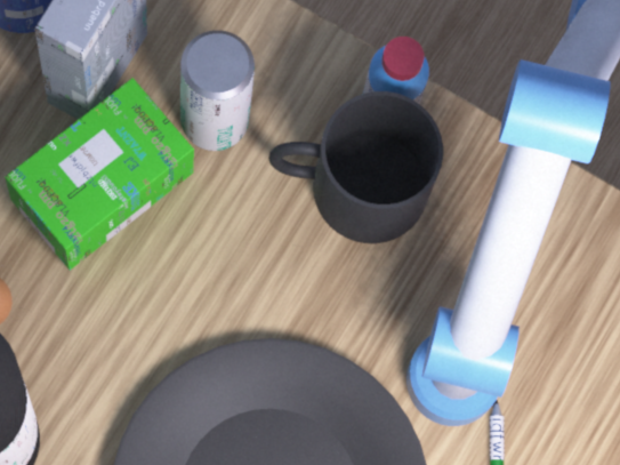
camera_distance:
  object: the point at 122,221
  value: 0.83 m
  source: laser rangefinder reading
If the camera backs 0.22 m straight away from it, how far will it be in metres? 1.05 m
